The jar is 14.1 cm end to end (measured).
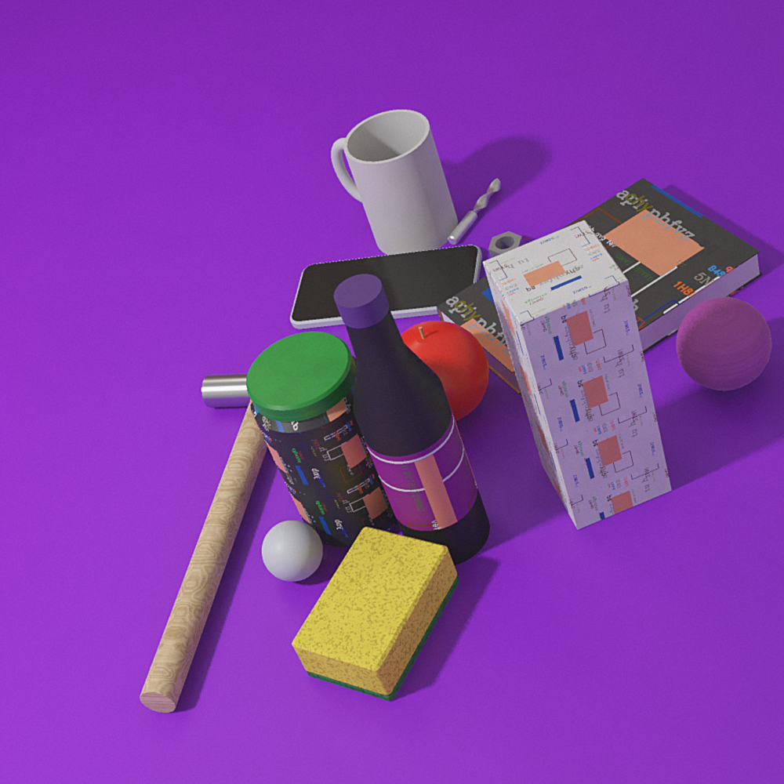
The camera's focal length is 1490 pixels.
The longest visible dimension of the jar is 14.1 cm.
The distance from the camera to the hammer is 95.4 cm.
